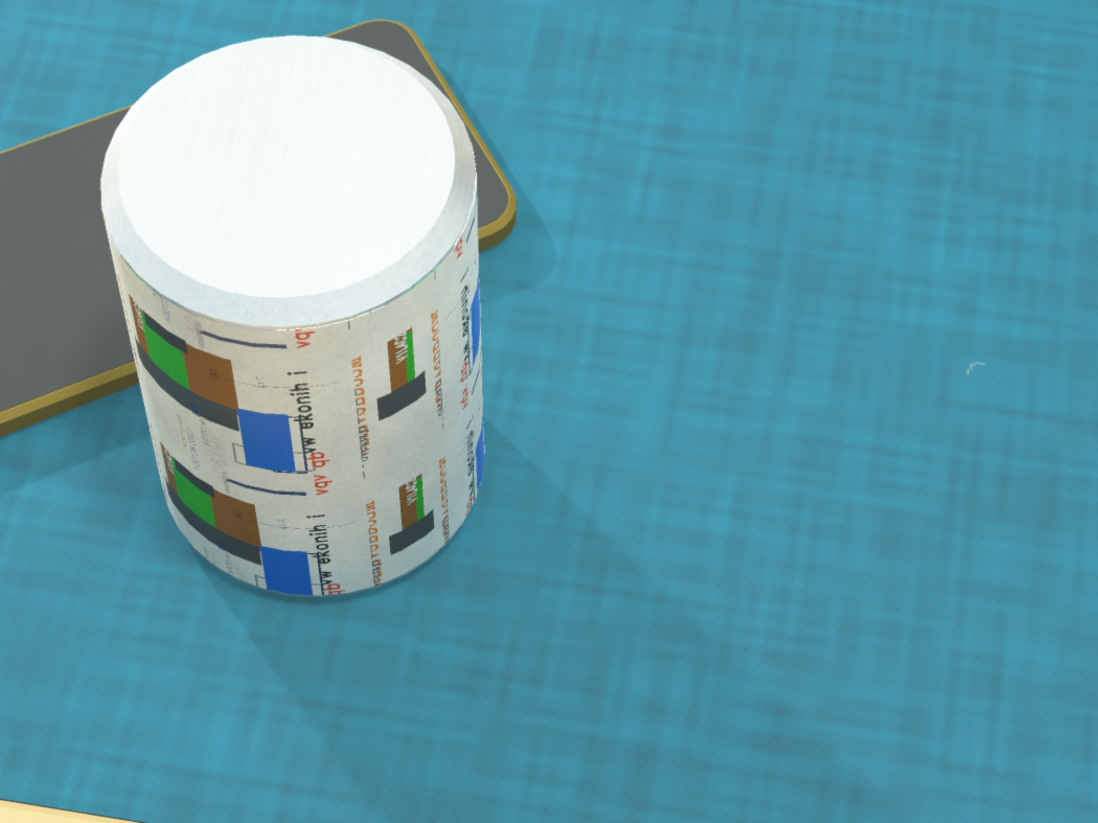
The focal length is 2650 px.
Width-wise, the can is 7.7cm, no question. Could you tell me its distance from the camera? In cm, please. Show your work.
Actual size ≈ 7.7 cm (as stated)
Edges: (126, 322), (479, 310)
Apparent size = sqrt((479 - 126)^2 + (322 - 310)^2) = 353 px
Depth = focal length * actual size / apparent size = 2650 * 7.7 / 353 = 57.8 cm
